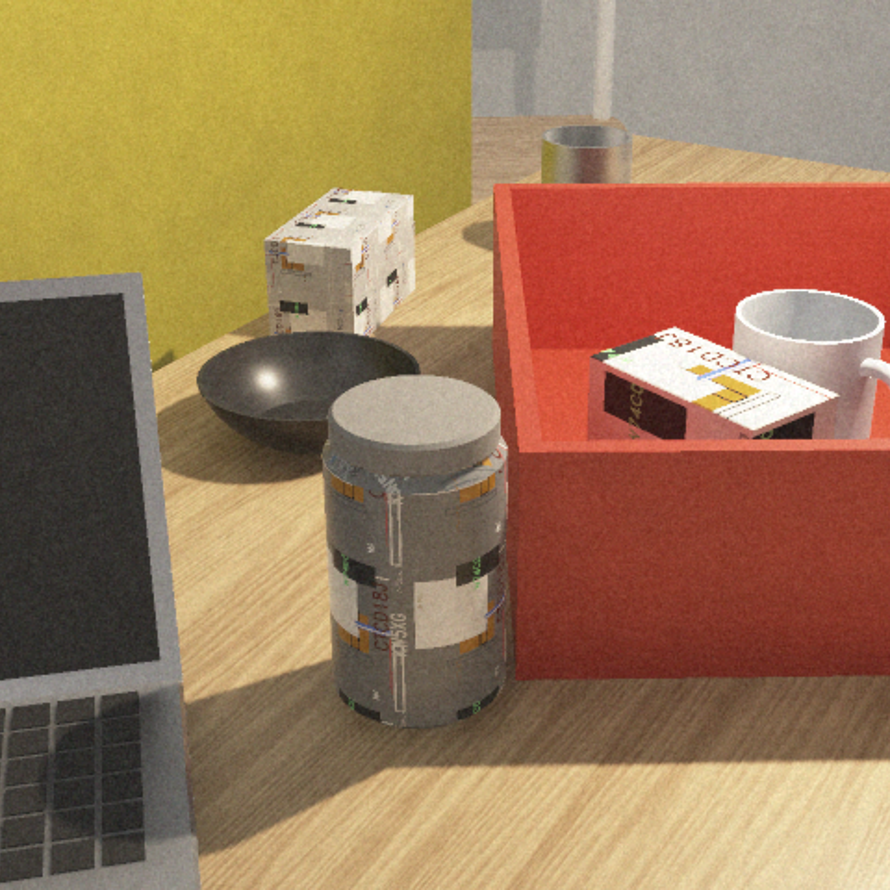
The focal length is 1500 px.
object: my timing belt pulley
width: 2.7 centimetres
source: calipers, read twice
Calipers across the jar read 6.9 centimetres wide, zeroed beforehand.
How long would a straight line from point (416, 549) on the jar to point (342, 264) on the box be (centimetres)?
40.2 centimetres
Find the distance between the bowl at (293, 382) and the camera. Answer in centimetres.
87.8 centimetres
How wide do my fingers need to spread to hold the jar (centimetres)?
6.9 centimetres
